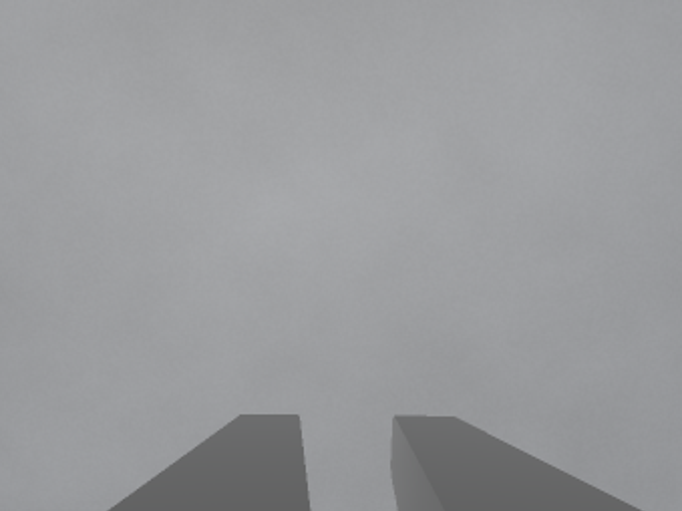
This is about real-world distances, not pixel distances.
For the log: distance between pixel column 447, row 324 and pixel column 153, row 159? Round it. 3 inches
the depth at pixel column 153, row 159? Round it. 6 inches
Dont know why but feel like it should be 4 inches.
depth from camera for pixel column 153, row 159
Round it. 6 inches
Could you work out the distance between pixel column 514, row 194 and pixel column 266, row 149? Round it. 2 inches
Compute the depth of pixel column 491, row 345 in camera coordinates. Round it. 7 inches
